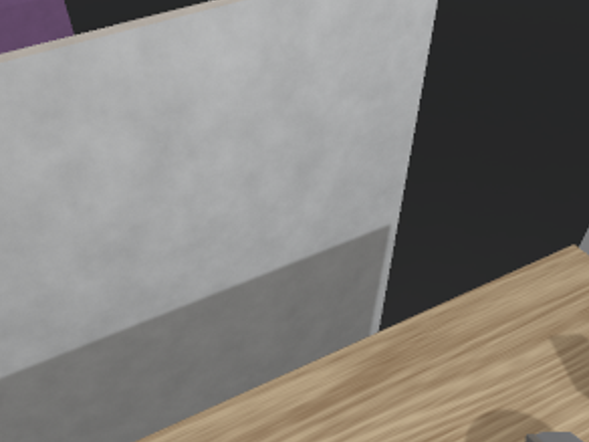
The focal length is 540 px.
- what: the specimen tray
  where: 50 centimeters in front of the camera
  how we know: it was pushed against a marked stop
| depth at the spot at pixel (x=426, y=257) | 181 centimeters |
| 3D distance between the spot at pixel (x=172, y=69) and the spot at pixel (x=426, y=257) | 136 centimeters |
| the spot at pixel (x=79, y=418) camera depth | 81 centimeters |
